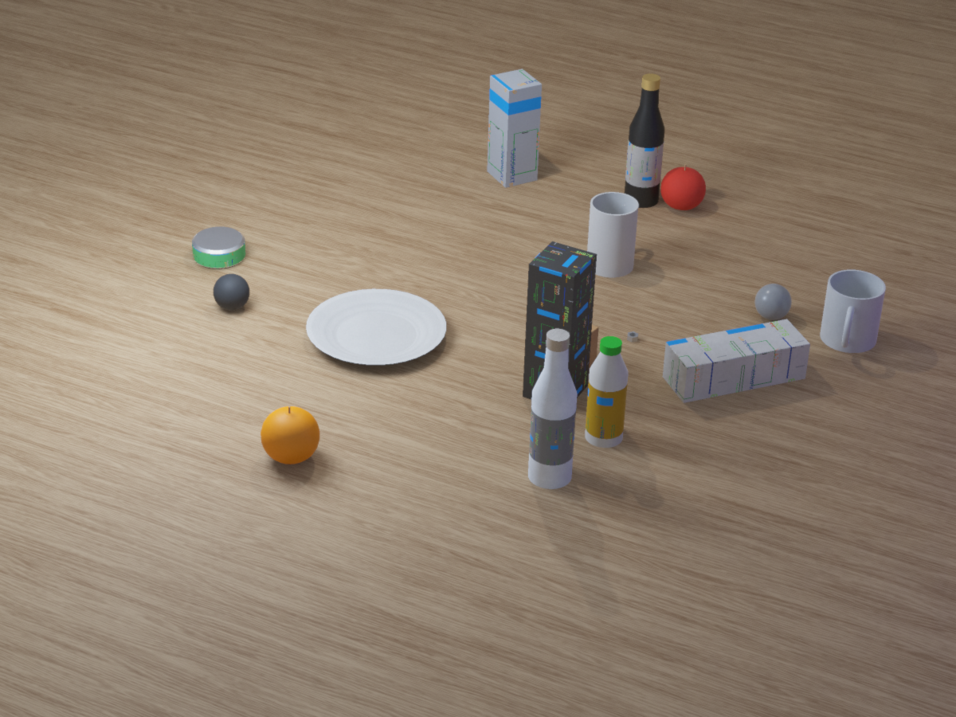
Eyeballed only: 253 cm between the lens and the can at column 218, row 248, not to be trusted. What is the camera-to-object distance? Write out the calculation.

Real size ≈ 8.4 cm
Edges: (192, 247), (244, 247)
Size in pixels = 244 − 192 = 52 px
Focal length ≈ 1870 px
Distance = focal length × real size / size in pixels = 1870 × 8.4 / 52 = 302.1 cm
